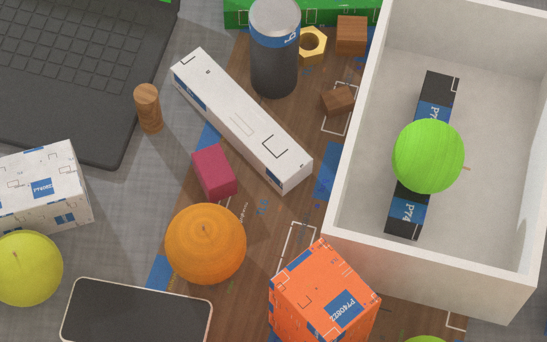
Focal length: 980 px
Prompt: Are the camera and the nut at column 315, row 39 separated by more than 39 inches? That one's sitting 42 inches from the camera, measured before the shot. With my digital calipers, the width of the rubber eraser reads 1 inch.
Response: Yes.

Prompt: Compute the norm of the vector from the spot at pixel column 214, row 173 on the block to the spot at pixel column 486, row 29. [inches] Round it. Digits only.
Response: 12

